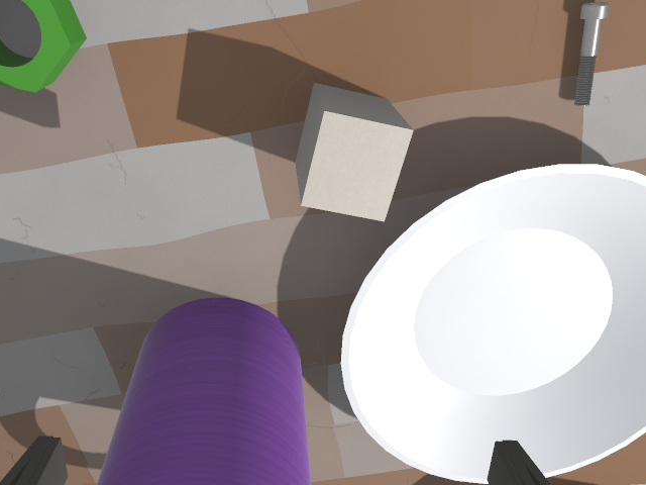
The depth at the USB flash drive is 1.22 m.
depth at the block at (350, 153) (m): 0.16
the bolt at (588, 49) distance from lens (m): 0.19
